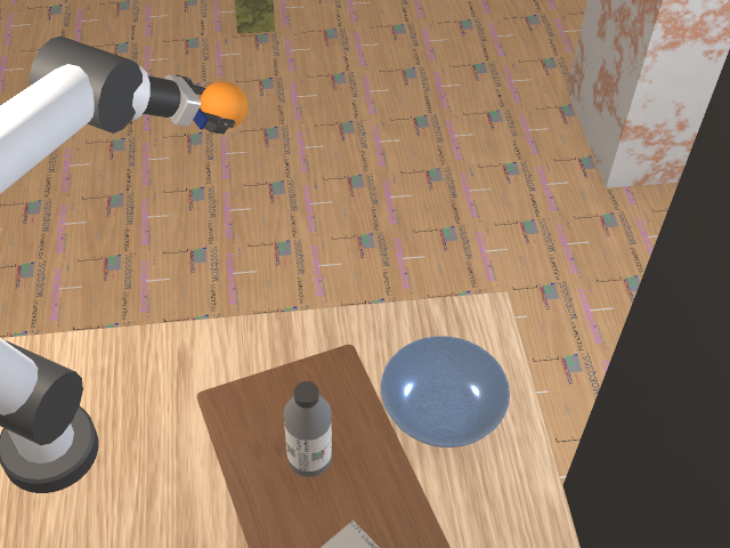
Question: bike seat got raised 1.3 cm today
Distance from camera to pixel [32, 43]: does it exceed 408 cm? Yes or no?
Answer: no

